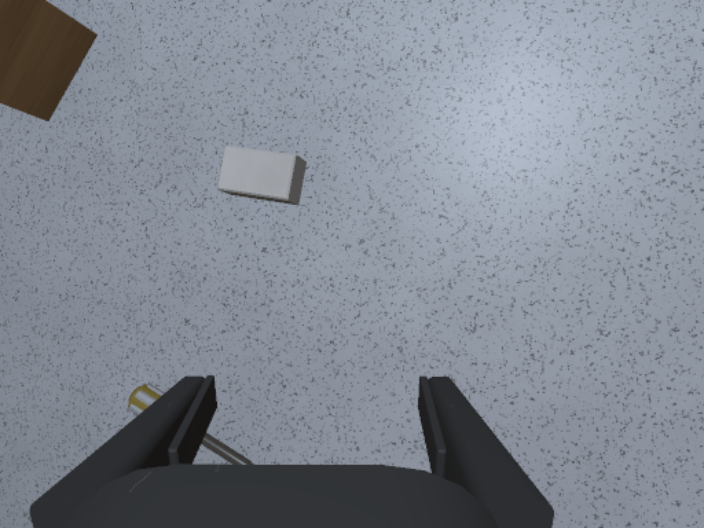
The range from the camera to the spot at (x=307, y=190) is 11.9 inches.
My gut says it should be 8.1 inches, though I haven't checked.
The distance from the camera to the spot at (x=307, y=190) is 11.9 inches.
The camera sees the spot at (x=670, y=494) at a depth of 9.7 inches.
